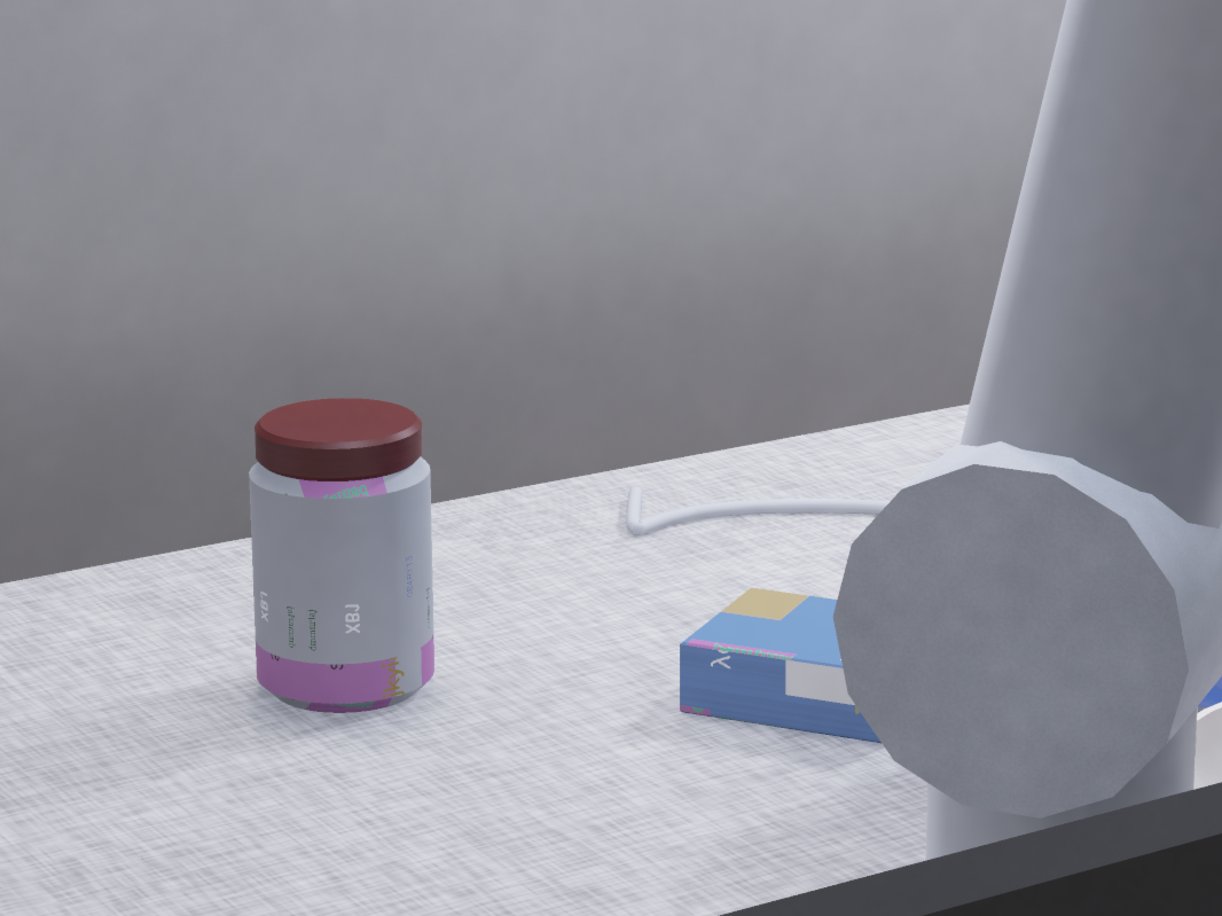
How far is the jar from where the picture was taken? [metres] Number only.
1.32
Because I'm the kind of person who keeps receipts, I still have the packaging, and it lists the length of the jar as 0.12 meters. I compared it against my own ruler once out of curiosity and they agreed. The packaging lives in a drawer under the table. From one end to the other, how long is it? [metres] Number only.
0.12
